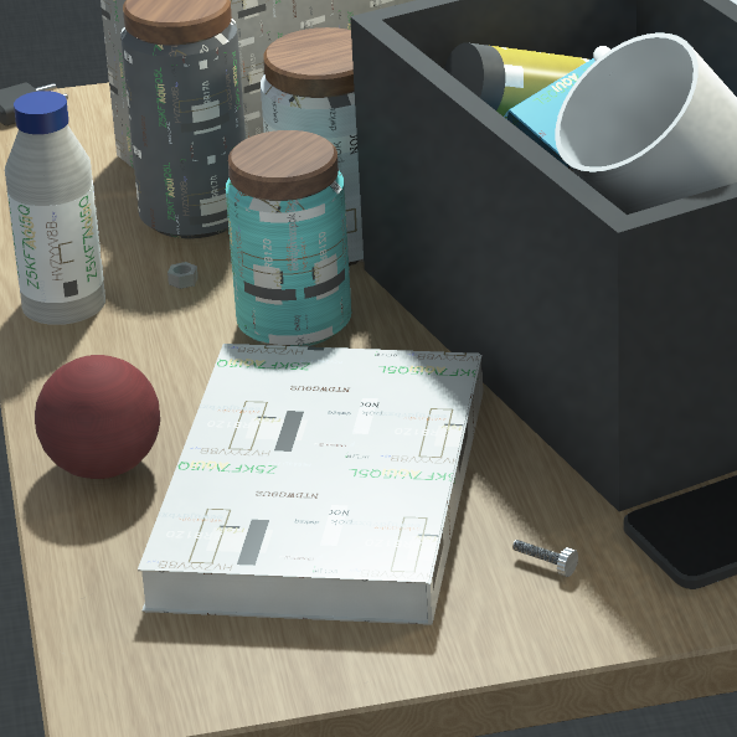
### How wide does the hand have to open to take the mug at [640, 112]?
0.3 ft.

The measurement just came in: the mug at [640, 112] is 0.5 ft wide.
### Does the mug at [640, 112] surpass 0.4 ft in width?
Yes.

